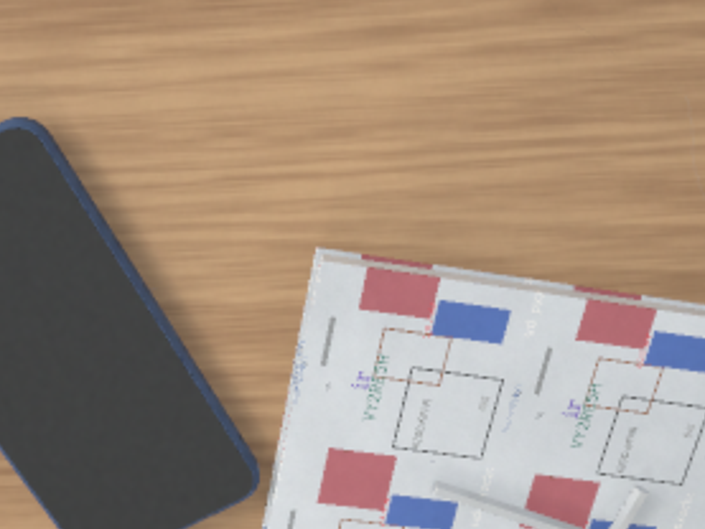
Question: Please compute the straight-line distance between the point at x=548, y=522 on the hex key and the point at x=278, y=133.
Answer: 158 mm

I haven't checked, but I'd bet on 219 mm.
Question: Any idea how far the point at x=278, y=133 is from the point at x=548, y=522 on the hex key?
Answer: 158 mm

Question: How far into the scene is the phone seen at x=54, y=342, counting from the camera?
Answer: 310 mm

